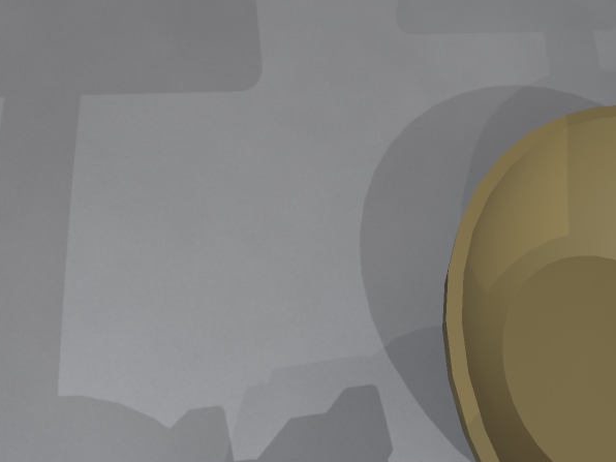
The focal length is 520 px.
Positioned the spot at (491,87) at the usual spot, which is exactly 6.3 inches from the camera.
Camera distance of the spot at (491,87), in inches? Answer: 6.3
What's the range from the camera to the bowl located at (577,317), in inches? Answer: 5.1
